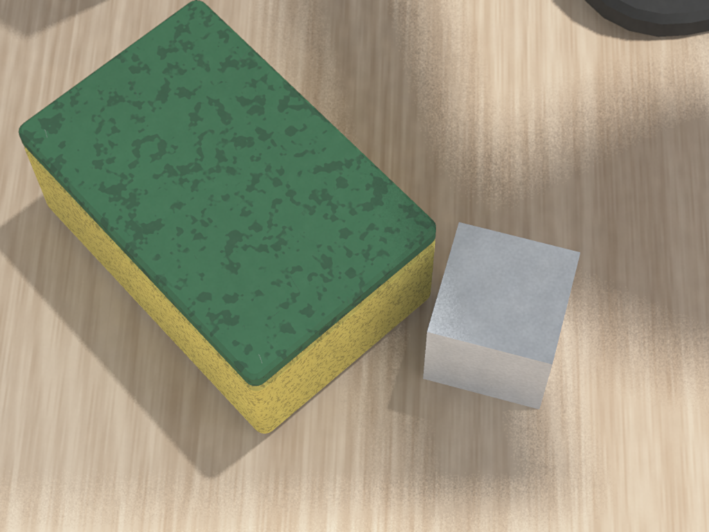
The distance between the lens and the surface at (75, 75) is 41.7cm.
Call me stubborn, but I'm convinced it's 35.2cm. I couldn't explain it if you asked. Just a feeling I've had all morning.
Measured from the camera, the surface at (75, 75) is 41.7cm away.
